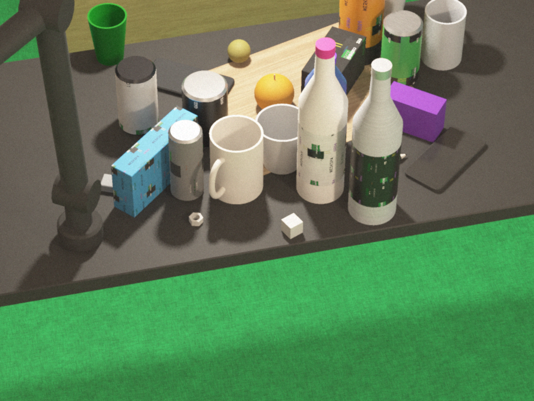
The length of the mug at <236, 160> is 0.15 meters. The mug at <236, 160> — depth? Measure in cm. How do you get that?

True size ~ 15.0 cm, as given
Endpoints: (235, 115), (235, 203)
Apparent size = 203 - 115 = 88 px
Focal length ~ 1790 px
Distance from the camera = focal length * true size / apparent size = 1790 * 15.0 / 88 = 305.1 cm
